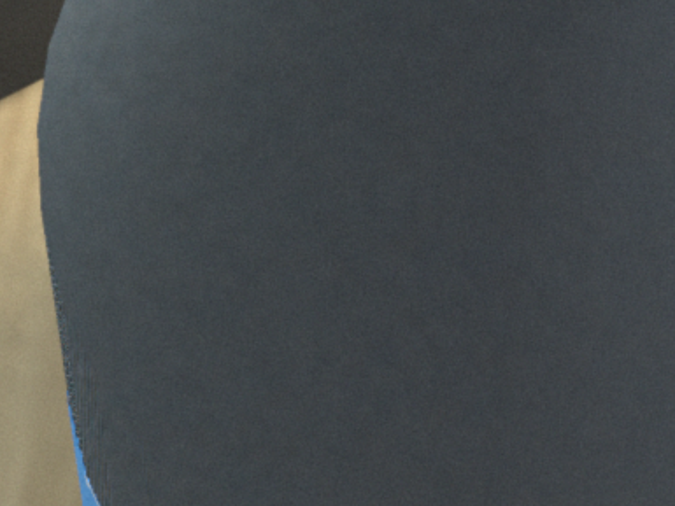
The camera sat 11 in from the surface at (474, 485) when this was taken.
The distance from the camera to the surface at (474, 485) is 11 in.
